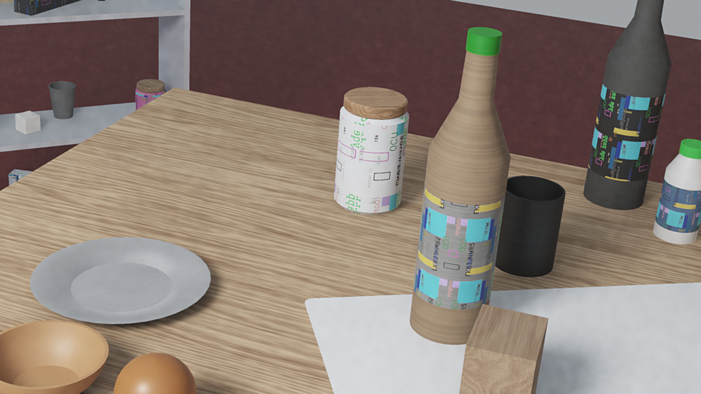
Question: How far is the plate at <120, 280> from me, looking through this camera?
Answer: The plate at <120, 280> sits about 110.7cm away.

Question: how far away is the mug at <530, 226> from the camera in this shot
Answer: I'd say 116cm.

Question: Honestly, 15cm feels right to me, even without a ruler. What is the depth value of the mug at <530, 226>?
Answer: I'd estimate 116cm.

